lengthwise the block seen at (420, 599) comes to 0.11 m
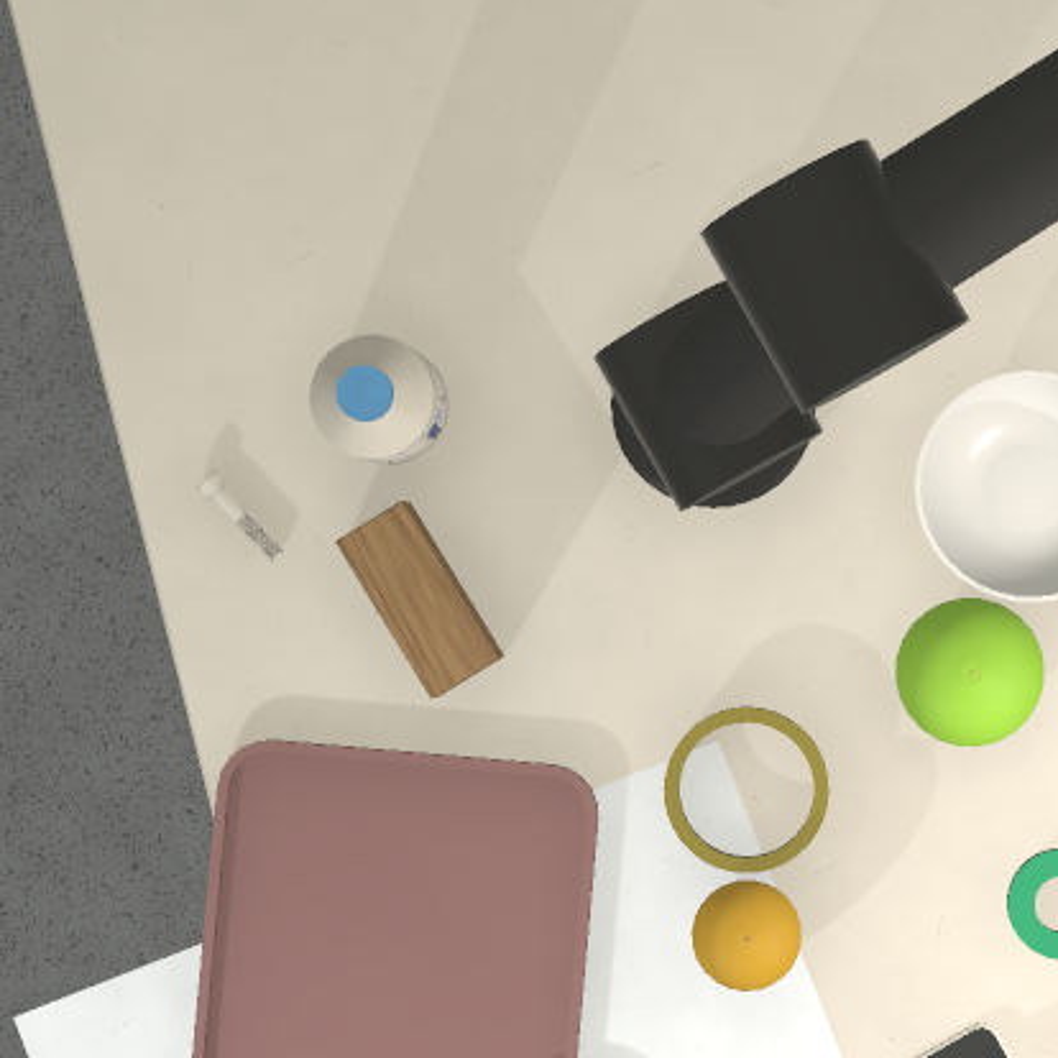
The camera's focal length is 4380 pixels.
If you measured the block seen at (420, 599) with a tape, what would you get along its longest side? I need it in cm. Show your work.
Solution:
True span ≈ 11.0 cm (as stated)
Answer: 11.0 cm
